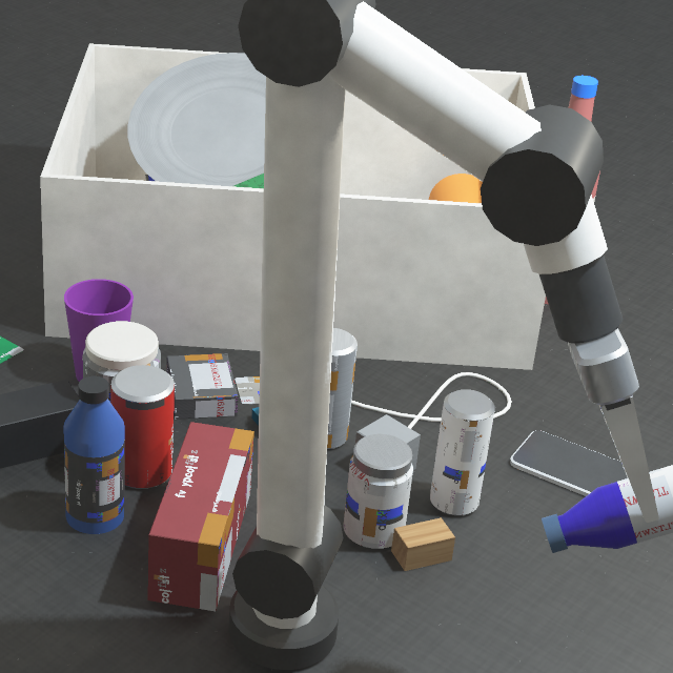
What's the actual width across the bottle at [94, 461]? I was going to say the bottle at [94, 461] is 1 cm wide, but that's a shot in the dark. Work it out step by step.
Depth ≈ 152.0 cm
Endpoints: (64, 455), (123, 455)
Size in pixels = 123 - 64 = 59 px
Focal length ≈ 1510 px
Physical size = depth × size in pixels / focal length = 152.0 × 59 / 1510 = 5.9 cm
